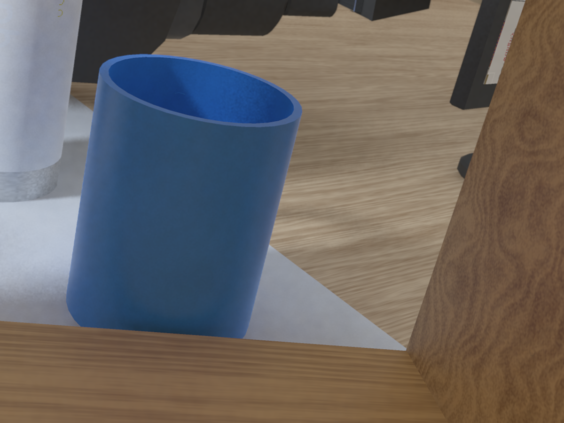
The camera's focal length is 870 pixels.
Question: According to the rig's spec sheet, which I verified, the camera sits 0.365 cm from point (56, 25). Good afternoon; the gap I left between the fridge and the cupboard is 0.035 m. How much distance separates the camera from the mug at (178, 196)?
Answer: 0.281 m.

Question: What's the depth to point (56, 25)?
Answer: About 0.365 m, going by the photo. Is 0.365 cm a typo?

